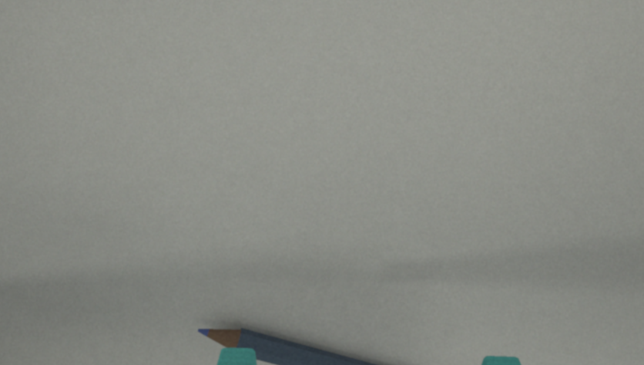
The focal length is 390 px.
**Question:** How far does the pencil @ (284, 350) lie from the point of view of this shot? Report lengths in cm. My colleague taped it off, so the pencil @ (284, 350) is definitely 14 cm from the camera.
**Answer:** 14 cm

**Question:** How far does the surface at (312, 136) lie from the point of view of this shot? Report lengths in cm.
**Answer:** 10.4 cm

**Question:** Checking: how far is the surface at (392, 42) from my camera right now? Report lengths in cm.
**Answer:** 9.1 cm

